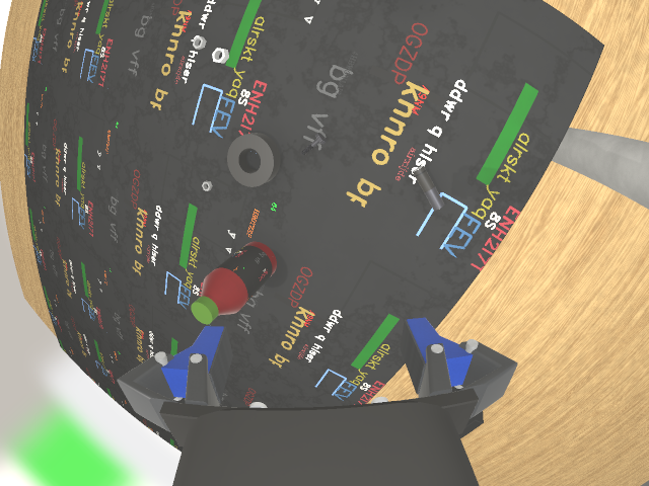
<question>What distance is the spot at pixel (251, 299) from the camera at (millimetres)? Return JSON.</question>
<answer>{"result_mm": 485}</answer>
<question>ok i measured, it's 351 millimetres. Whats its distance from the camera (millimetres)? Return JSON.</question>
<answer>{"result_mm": 351}</answer>
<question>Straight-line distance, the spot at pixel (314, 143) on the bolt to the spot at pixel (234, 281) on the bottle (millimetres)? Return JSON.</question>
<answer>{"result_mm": 134}</answer>
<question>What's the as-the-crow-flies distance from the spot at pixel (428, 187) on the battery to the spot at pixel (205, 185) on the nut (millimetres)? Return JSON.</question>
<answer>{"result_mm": 219}</answer>
